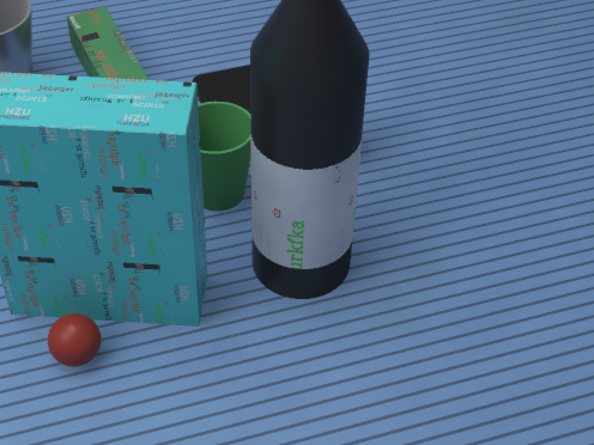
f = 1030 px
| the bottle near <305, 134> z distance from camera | 75.4 centimetres. |
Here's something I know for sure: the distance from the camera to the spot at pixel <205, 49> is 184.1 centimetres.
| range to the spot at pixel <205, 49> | 184.1 centimetres. |
